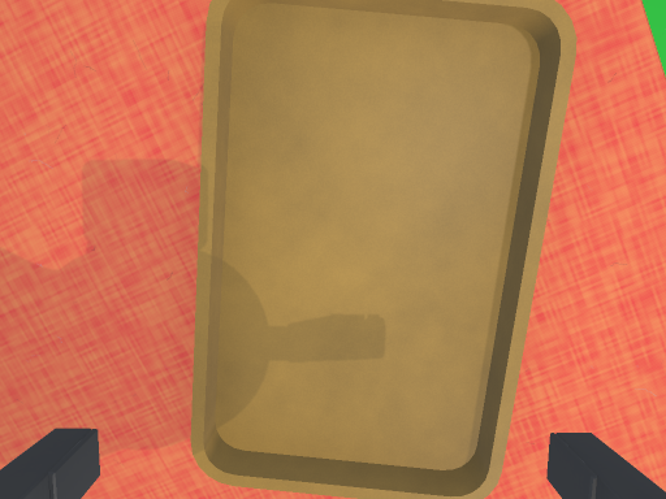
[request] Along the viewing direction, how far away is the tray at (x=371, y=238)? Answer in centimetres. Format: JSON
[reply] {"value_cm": 21.8}
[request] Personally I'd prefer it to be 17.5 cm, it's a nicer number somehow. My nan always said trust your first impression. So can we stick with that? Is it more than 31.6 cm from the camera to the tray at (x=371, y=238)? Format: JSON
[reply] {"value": false}
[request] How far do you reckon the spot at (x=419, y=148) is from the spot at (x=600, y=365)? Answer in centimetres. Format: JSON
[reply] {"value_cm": 15}
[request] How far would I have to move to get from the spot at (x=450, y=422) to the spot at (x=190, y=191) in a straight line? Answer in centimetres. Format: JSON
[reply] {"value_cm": 18.3}
